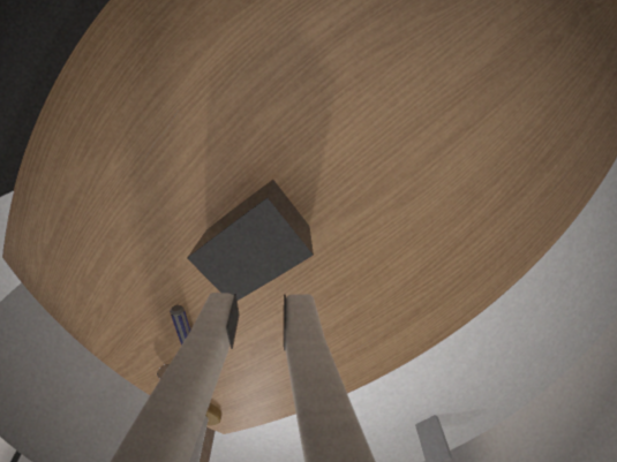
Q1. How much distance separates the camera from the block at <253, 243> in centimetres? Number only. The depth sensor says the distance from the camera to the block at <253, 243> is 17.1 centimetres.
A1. 17.1

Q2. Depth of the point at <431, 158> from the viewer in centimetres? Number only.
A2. 20.2

